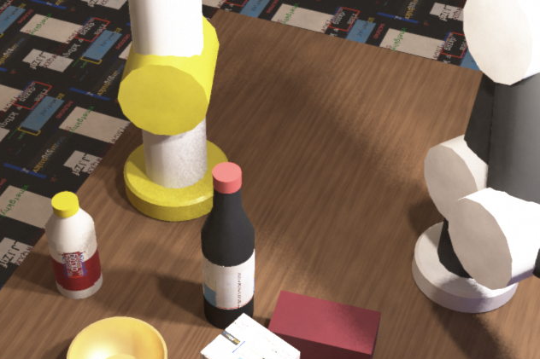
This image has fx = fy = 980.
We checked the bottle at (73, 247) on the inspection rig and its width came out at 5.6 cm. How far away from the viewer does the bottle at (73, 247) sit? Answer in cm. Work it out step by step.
Actual size = 5.6 cm (as stated)
Edge pixels: (49, 248), (96, 241)
Size in pixels = √((96 - 49)² + (248 - 241)²) = 48 px
Distance from the camera = focal length · actual size / size in pixels = 980 · 5.6 / 48 = 114.3 cm
